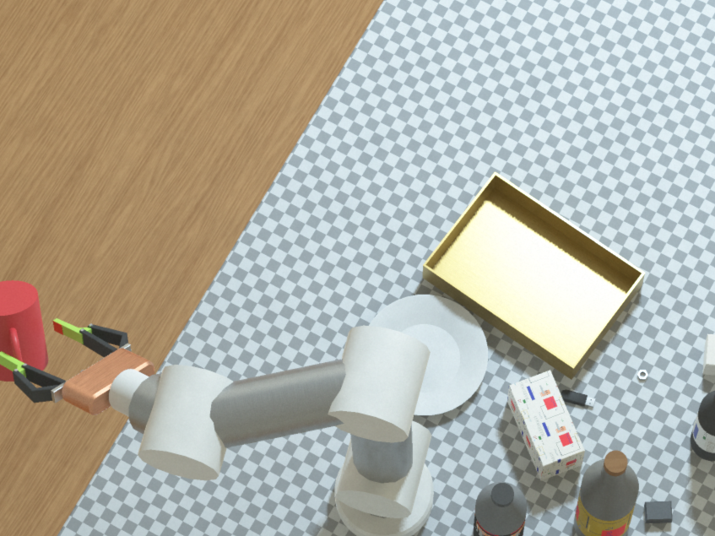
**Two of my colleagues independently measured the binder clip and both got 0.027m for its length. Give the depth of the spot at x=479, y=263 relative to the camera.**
4.3m

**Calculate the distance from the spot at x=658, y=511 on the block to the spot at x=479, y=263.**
0.4m

